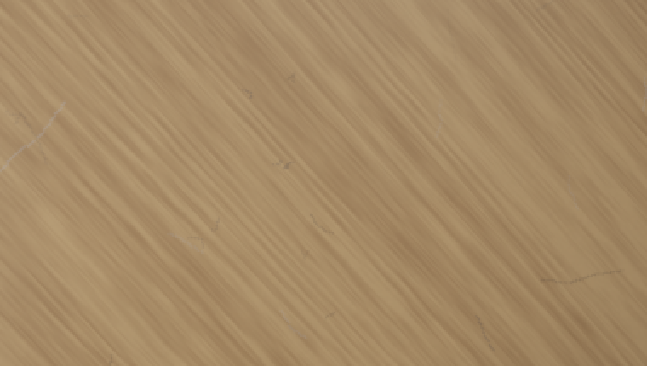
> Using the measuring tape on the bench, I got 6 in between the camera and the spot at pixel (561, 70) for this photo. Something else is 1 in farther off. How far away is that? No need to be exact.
7 in
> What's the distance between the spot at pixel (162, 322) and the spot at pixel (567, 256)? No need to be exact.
~3 in
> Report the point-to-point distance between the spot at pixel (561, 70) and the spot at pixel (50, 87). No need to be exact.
~3 in
